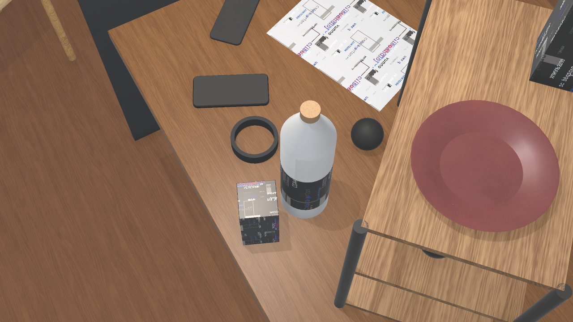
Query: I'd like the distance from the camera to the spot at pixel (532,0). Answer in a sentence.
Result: The distance from the camera to the spot at pixel (532,0) is 147.1 centimetres.
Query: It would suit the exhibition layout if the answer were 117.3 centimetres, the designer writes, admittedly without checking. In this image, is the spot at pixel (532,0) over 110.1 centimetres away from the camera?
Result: yes
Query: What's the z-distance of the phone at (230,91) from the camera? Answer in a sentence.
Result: Relative to the camera, the phone at (230,91) sits at a depth of 135.2 centimetres.
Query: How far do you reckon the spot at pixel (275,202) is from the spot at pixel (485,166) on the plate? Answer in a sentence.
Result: The 3D distance between the spot at pixel (485,166) on the plate and the spot at pixel (275,202) comes to 36.6 centimetres.
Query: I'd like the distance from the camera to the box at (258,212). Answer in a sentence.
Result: Seen from the camera, the box at (258,212) lies at a depth of 110.8 centimetres.
